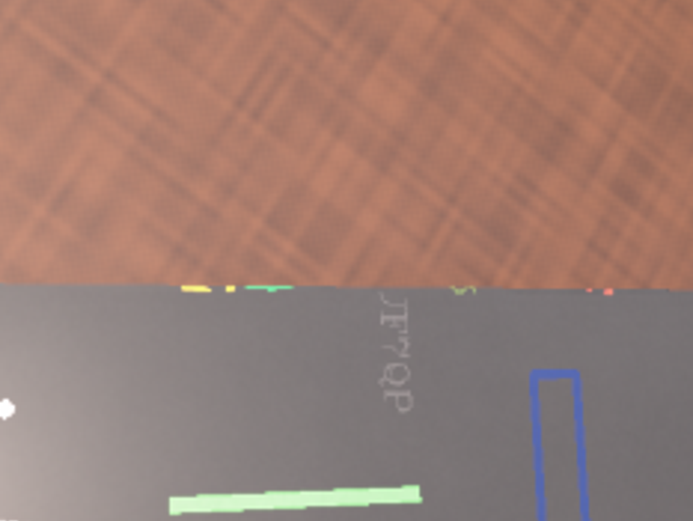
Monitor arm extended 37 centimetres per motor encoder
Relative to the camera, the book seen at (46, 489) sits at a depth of 13 centimetres.
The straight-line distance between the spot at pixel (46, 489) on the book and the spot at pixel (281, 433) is 3 centimetres.
